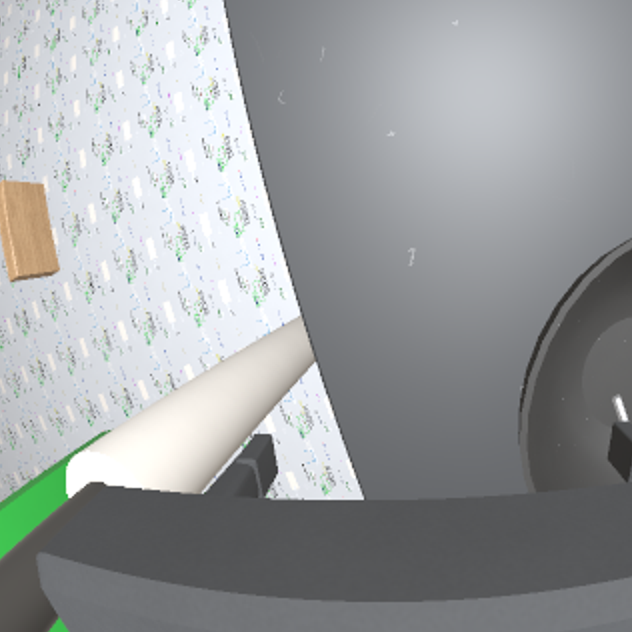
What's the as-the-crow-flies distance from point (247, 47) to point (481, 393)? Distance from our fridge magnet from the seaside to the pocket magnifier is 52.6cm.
24.3cm
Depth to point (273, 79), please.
22.4cm
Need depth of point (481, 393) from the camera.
22.3cm
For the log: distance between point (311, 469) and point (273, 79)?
123.8cm
